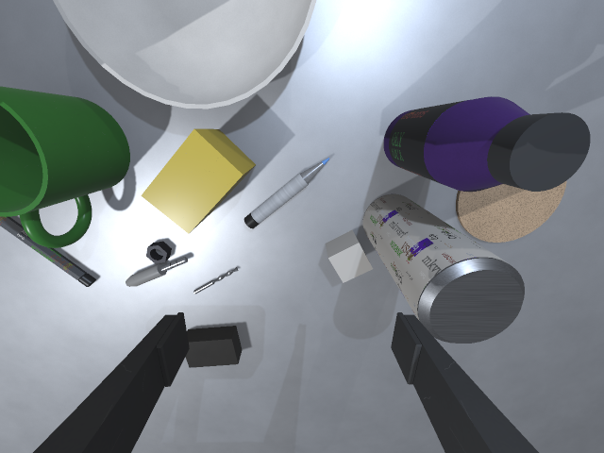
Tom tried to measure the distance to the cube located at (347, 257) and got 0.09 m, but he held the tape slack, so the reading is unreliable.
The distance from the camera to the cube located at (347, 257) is 0.23 m.
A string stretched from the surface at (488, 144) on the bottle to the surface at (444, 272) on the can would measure 0.06 m.
